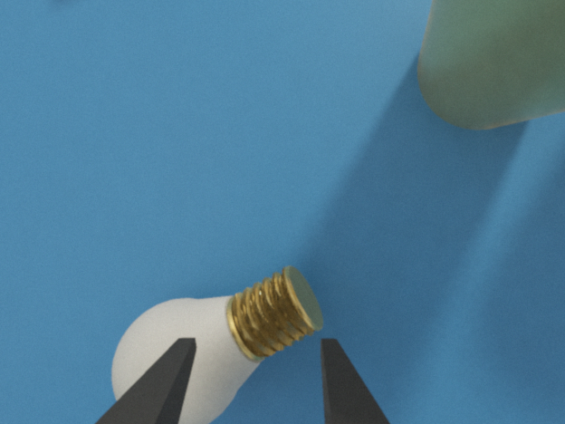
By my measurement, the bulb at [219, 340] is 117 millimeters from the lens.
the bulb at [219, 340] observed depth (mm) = 117
